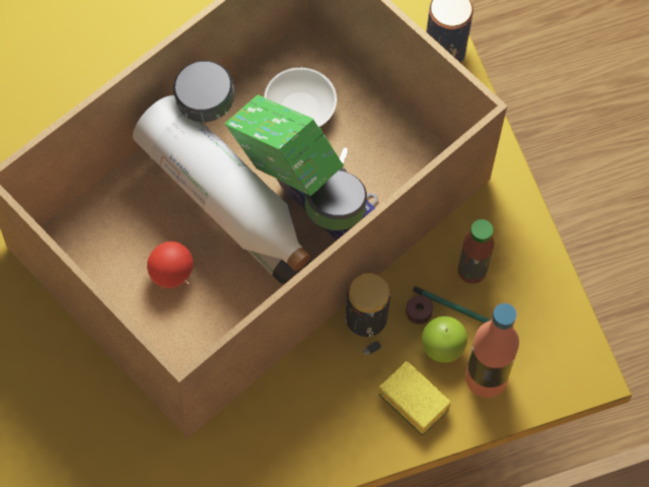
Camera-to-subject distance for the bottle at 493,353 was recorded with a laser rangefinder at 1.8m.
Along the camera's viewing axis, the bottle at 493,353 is 1.8m out.
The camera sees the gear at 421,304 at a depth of 1.9m.
